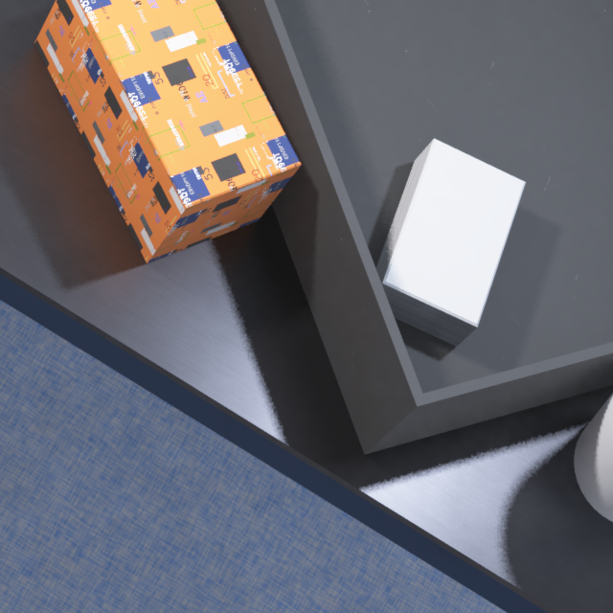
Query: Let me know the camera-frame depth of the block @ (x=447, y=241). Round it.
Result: Approx. 131cm
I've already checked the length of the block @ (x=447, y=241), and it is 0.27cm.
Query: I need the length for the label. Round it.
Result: Roughly 9cm. The 0.27cm figure must have the wrong number or unit.
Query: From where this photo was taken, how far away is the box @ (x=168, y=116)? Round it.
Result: Approx. 123cm
